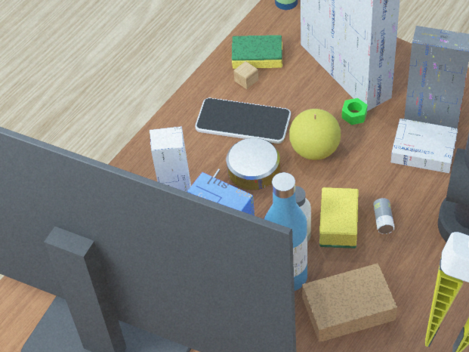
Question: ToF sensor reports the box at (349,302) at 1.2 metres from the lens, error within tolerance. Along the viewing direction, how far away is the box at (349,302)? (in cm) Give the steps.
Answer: Distance from the camera = 120.0 cm, as given
No estimate is needed, so the answer is 120.0 cm.
